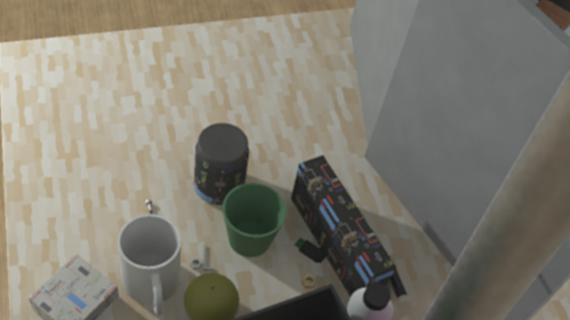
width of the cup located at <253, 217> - 8.2 cm.
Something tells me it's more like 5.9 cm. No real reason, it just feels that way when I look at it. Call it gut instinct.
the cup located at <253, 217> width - 8.2 cm.
